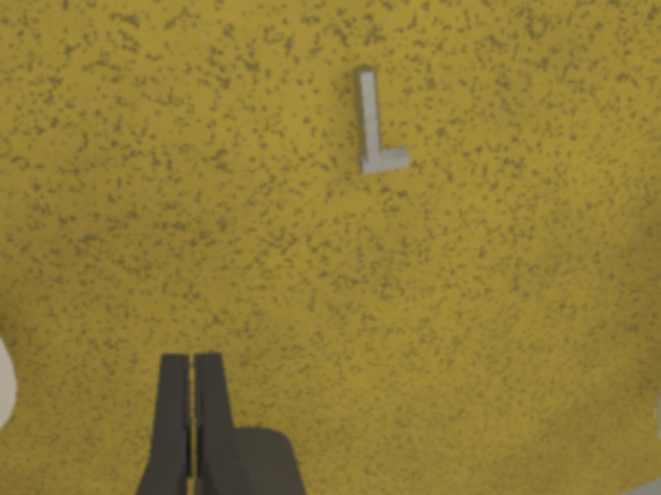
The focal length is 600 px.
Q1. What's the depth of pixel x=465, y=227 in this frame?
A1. 0.252 meters

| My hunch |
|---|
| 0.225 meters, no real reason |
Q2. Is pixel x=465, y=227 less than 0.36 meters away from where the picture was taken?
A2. yes

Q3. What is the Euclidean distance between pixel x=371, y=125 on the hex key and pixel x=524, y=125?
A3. 0.065 meters

